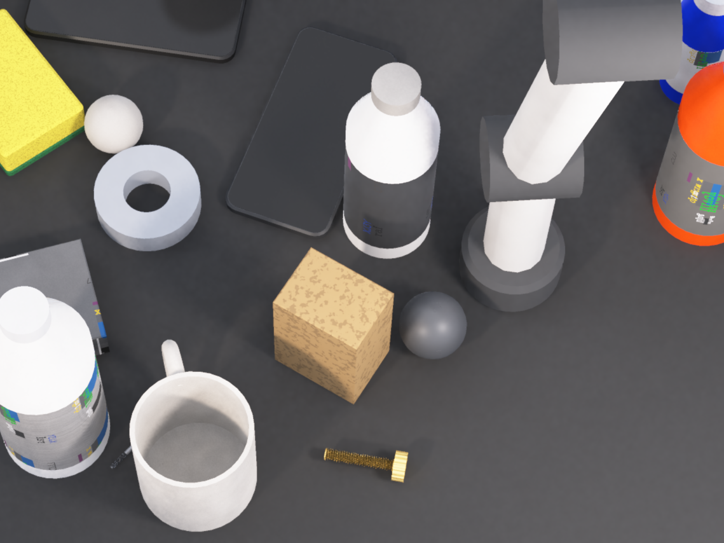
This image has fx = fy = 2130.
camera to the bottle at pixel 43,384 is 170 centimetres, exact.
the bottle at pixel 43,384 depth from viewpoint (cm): 170
